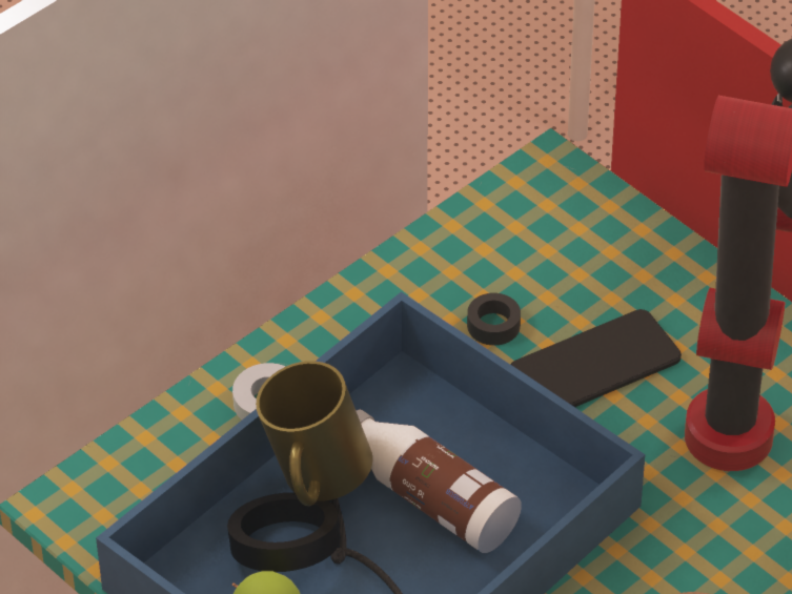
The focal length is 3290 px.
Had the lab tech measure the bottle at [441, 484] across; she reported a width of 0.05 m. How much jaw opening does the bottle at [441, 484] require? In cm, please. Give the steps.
True size ≈ 5.0 cm, as given
No estimate is needed, so the answer is 5.0 cm.
